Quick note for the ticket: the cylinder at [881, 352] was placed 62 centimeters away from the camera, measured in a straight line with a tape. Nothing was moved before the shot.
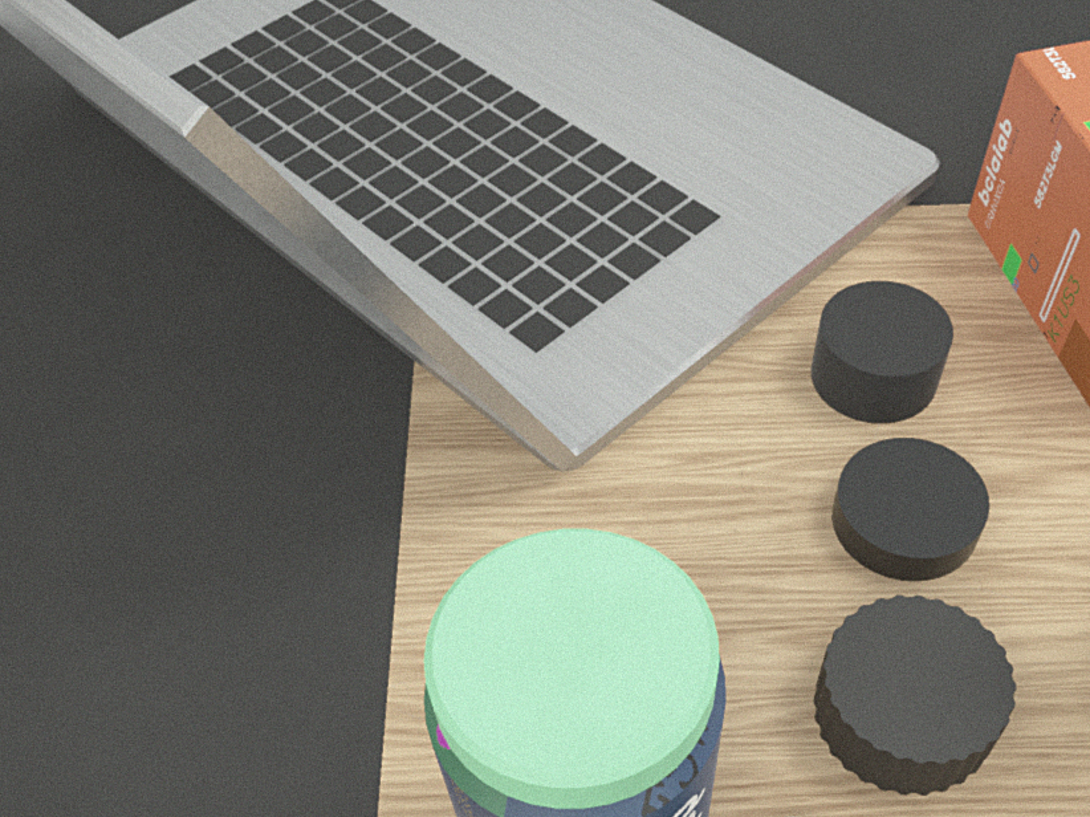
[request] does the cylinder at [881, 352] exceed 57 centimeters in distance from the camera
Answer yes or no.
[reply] yes
